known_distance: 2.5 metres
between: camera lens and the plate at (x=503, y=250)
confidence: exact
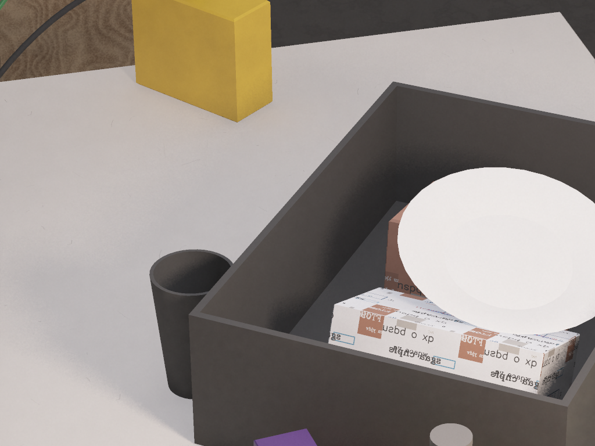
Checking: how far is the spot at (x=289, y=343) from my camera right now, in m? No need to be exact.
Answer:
2.3 metres
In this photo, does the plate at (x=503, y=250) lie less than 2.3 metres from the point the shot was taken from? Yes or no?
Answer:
No
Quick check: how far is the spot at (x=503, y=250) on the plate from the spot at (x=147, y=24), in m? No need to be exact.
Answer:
0.7 metres
